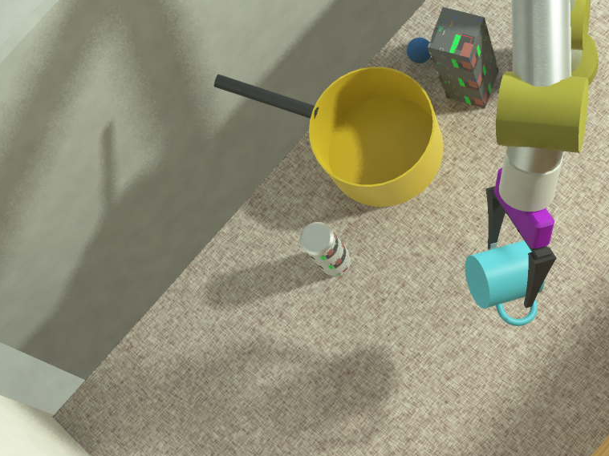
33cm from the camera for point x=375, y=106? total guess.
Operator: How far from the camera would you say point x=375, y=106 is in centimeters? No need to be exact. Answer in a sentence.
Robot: In camera coordinates, point x=375, y=106 has a depth of 222cm.
